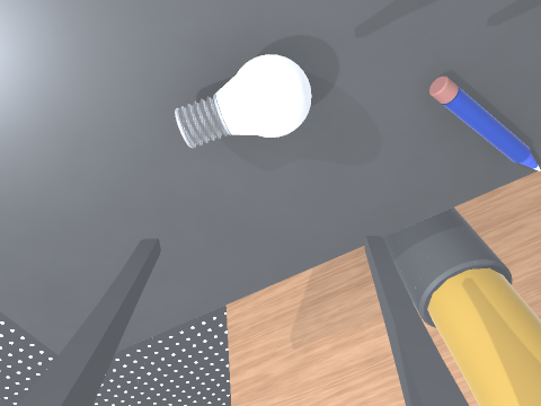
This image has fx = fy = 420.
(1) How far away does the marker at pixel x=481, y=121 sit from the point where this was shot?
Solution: 28.4 cm
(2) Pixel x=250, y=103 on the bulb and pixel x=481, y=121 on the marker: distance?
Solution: 16.7 cm
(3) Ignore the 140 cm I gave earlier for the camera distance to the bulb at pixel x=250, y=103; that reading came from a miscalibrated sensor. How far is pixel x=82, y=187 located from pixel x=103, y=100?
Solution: 6.6 cm
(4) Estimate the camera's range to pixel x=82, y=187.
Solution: 29.1 cm
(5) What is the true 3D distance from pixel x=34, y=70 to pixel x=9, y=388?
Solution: 144.1 cm
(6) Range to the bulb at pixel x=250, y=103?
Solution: 22.8 cm
